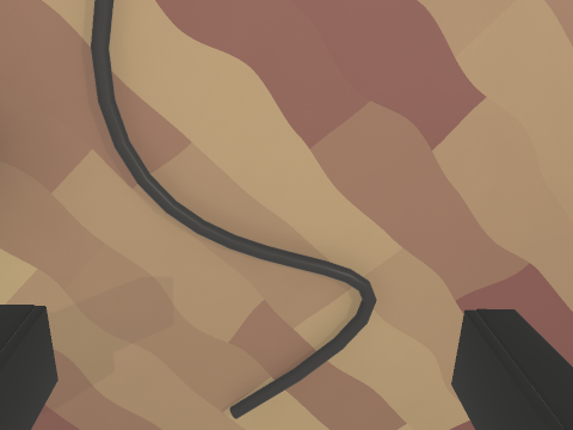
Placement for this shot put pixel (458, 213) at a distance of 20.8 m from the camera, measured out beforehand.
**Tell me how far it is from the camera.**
It looks closer to 20.8 cm, so I'd double-check that 20.8 m.

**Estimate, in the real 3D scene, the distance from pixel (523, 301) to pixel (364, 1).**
It's about 14.4 cm.

